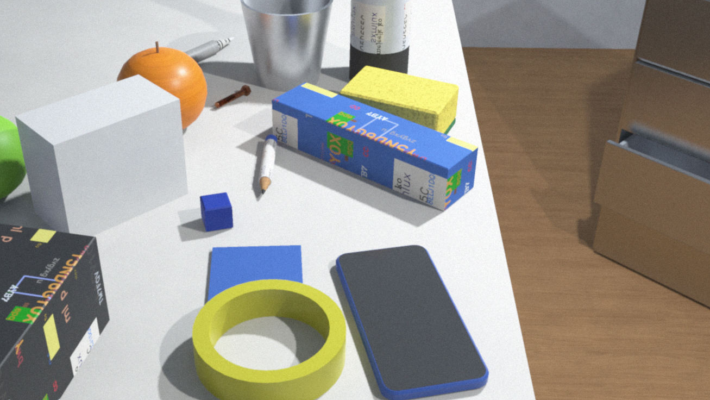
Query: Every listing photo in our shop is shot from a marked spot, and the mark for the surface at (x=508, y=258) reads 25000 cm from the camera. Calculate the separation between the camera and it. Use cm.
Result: It looks closer to 195.6 cm, so I'd double-check that 25000 cm.
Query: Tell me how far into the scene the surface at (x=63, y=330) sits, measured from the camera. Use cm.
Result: It's roughly 53.5 cm from the lens.
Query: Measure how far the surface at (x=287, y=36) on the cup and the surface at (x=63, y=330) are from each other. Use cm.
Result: 40.5 cm
